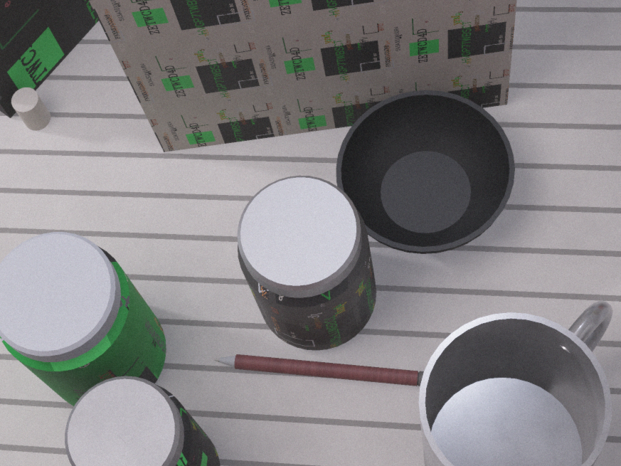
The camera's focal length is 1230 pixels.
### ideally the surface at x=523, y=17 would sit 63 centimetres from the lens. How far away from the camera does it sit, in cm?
77.9 centimetres.

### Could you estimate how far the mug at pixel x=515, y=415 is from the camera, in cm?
68.2 centimetres.

